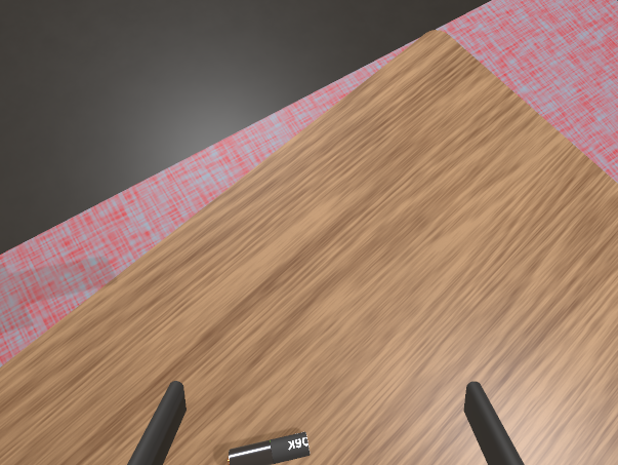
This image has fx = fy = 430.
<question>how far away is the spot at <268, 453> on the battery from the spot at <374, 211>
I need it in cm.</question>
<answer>18.4 centimetres</answer>
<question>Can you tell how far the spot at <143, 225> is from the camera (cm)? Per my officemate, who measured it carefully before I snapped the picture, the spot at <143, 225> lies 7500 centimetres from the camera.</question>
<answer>7500 centimetres can't be right. It looks like about 32.3 centimetres.</answer>
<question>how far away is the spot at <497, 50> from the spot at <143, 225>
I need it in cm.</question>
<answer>33.9 centimetres</answer>
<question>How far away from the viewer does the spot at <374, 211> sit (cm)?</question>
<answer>33.7 centimetres</answer>
